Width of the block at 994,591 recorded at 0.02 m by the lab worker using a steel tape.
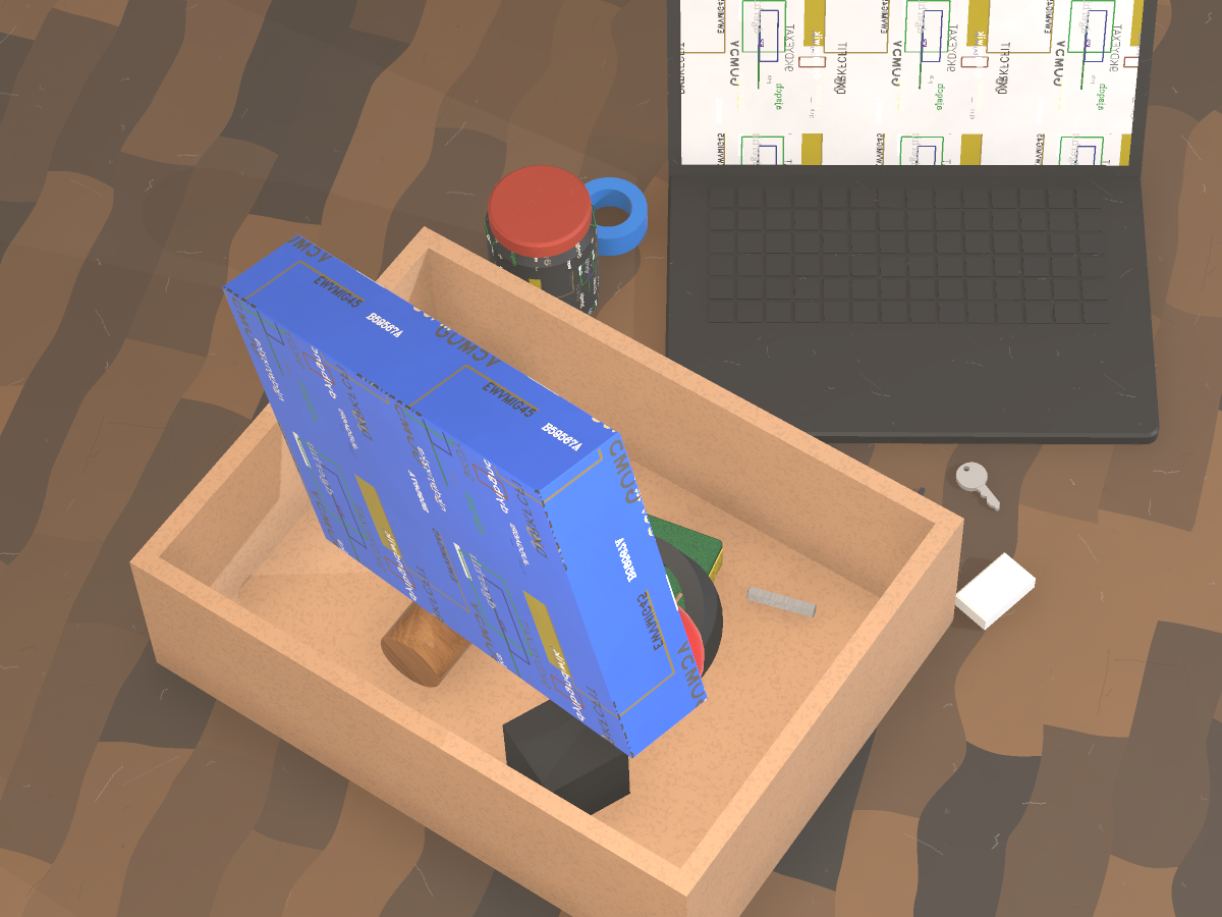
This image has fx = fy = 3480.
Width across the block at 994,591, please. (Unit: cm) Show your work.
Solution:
True span ≈ 2.0 cm (from the question)
Answer: 2.0 cm
